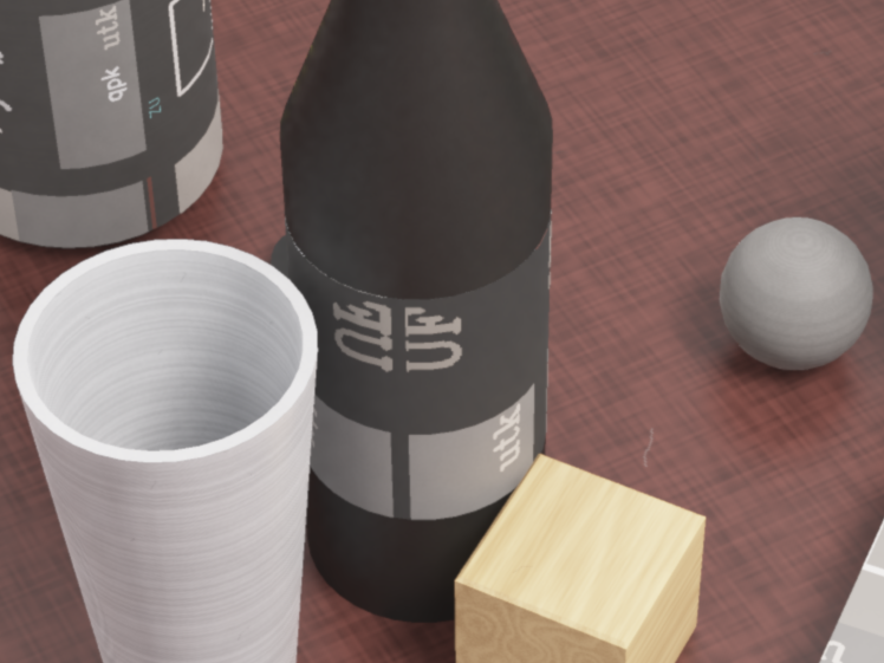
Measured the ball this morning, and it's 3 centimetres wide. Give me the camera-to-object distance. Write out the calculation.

Actual span = 3.0 cm (your figure)
Edge pixels: (720, 293), (871, 293)
Span in pixels = 871 − 720 = 151 px
Focal length ≈ 3030 px
Depth = focal length × actual span / span in pixels = 3030 × 3.0 / 151 = 60.2 cm
